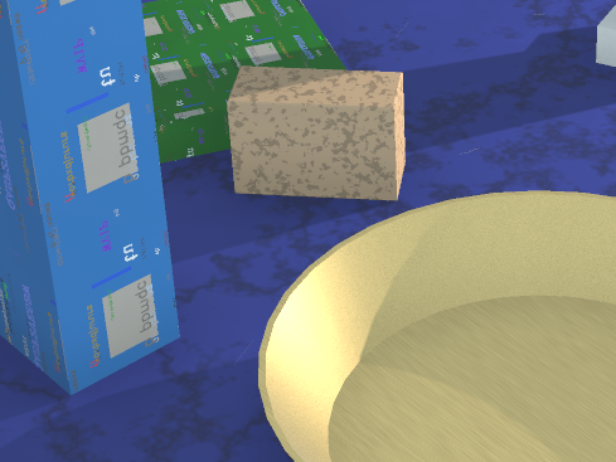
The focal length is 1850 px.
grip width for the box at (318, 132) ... 8.8 cm.
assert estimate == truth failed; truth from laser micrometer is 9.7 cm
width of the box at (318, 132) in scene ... 9.7 cm.
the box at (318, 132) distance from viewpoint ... 102.5 cm.
